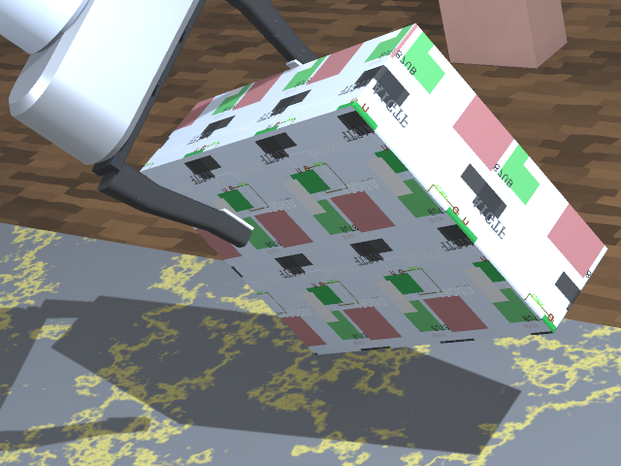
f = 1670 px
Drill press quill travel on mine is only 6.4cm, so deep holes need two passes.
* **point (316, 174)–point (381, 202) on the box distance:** 4cm
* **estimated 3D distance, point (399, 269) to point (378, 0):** 280.3cm
